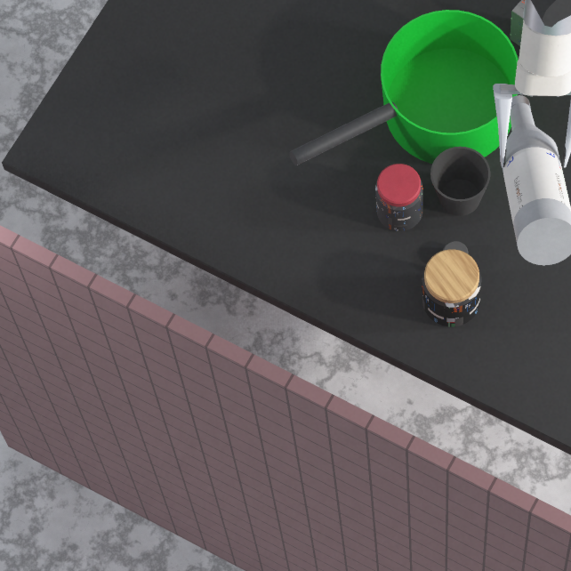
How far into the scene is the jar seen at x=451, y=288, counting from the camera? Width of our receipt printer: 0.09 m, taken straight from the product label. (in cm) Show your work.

Actual size ≈ 8.1 cm
Edges: (422, 287), (480, 287)
Size in pixels = 480 - 422 = 58 px
Focal length ≈ 2480 px
Depth = focal length * actual size / size in pixels = 2480 * 8.1 / 58 = 346.3 cm
